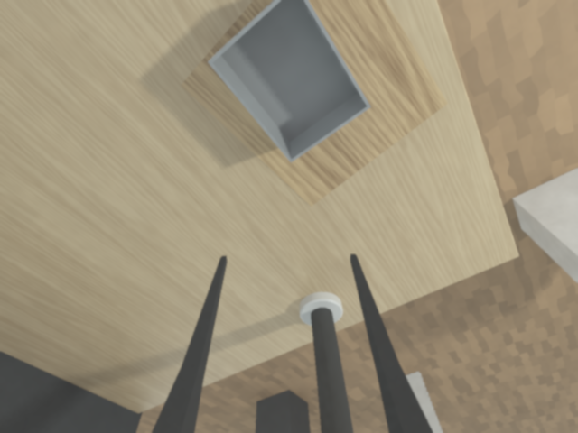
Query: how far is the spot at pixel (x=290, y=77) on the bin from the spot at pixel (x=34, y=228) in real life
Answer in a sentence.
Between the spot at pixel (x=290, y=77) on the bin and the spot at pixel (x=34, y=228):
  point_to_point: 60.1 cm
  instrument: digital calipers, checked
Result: I get 60.1 cm.
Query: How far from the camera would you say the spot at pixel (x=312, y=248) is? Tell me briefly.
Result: Depth: 72 cm.
